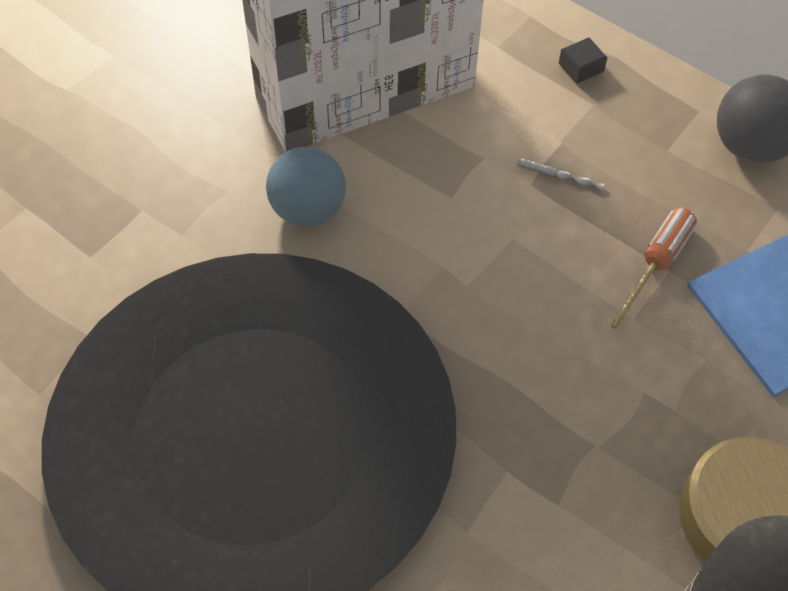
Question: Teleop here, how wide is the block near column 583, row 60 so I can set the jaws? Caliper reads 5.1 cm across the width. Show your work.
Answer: Real span = 5.1 cm (given)
Answer: 5.1 cm
